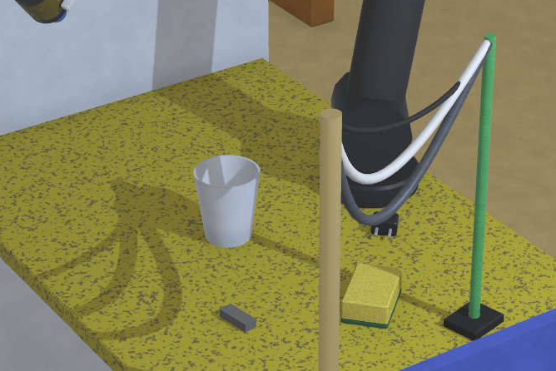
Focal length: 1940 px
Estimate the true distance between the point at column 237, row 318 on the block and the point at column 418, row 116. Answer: approx. 1.4 feet
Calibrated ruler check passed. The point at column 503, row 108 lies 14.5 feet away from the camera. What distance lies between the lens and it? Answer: 14.5 feet
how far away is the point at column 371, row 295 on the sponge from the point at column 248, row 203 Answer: approx. 0.7 feet
